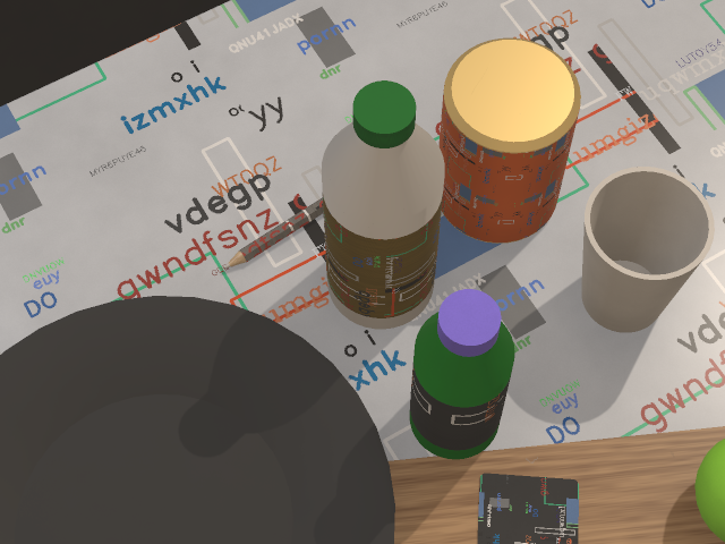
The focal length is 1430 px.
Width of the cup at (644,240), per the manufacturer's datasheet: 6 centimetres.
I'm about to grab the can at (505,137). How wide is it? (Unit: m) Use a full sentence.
The can at (505,137) has a width of 0.066 m.
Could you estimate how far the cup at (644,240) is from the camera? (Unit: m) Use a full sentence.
Seen from the camera, the cup at (644,240) lies at a depth of 0.76 m.
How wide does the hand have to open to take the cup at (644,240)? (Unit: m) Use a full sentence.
The width of the cup at (644,240) is 0.06 m.
